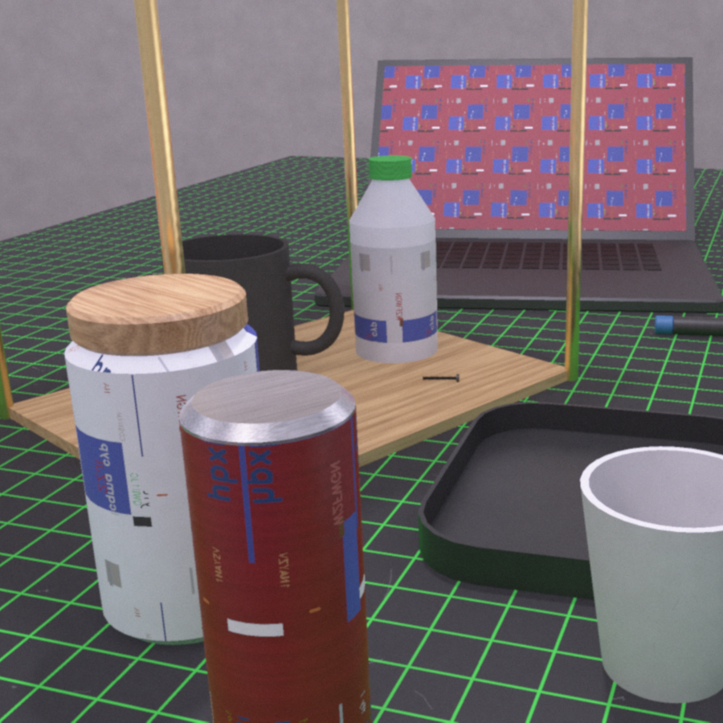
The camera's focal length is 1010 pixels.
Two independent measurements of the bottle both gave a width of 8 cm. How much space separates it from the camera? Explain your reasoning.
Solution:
Actual span ≈ 8.0 cm, as given
Edges: (351, 260), (435, 258)
Apparent span = √((435 − 351)² + (260 − 258)²) = 84 px
Depth = focal length × actual span / apparent span = 1010 × 8.0 / 84 = 96.2 cm
